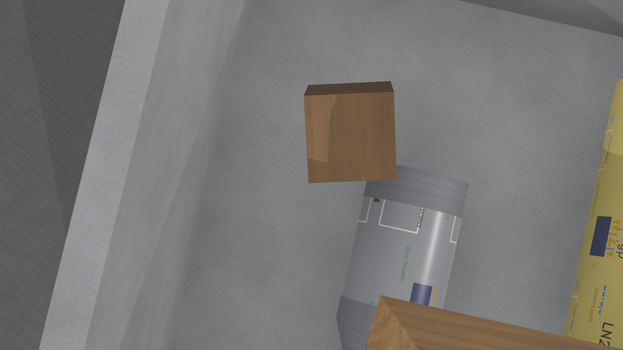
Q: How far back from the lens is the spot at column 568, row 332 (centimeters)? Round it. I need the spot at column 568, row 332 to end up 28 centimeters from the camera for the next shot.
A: Approximately 35 centimeters.
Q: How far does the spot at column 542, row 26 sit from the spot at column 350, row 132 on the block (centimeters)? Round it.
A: Around 13 centimeters, point to point.
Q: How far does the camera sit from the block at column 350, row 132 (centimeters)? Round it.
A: The block at column 350, row 132 sits about 33 centimeters away.
